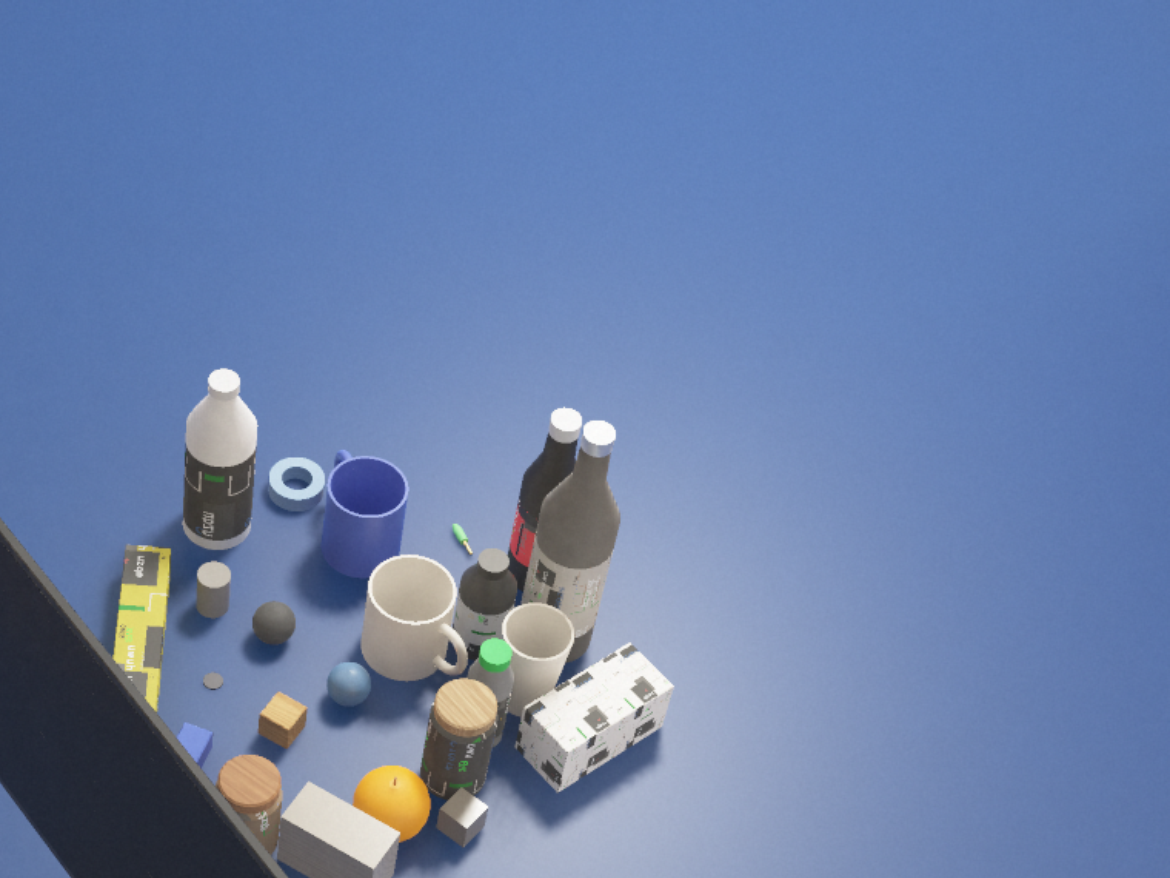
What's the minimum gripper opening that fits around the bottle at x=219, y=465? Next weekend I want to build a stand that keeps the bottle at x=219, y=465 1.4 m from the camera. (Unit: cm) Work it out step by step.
Distance ≈ 238.4 cm
Edges: (184, 458), (254, 460)
Apparent size = √((254 - 184)² + (460 - 458)²) = 70 px
Focal length ≈ 2440 px
Actual size = distance · apparent size / focal length = 238.4 · 70 / 2440 = 6.8 cm
